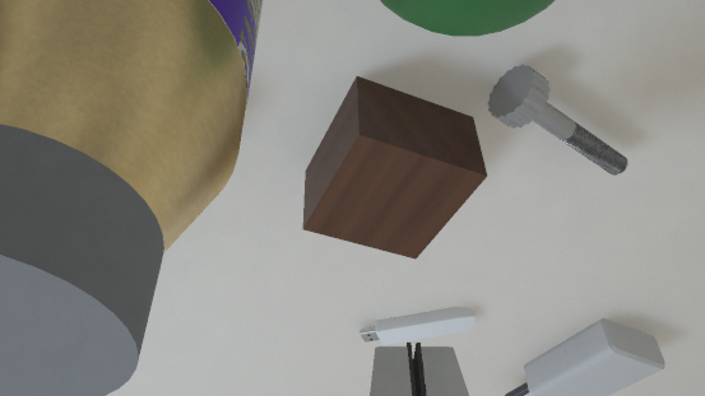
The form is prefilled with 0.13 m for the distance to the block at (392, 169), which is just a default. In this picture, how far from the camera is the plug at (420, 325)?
0.231 m
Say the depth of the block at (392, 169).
0.145 m
